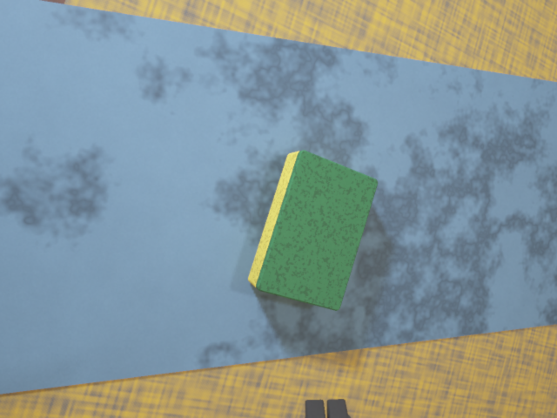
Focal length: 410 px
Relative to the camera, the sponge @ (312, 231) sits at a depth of 26.9 centimeters.
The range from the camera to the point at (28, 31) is 23.8 centimeters.
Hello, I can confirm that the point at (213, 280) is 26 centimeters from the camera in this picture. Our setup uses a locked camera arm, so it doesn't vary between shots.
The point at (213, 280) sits 26 centimeters from the camera.
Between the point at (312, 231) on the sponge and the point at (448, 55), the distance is 18.2 centimeters.
